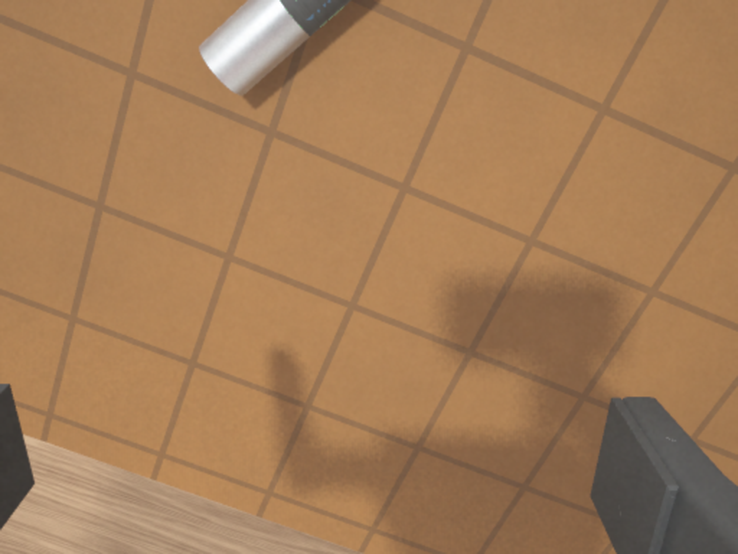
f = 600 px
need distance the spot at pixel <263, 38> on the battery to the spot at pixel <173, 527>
1322 millimetres.

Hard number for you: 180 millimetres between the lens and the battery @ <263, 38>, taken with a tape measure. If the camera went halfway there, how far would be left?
90 millimetres.

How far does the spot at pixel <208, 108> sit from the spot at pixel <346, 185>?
55 millimetres.

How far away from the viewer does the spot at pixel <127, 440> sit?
264 millimetres.

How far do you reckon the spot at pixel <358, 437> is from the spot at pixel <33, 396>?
141 millimetres.

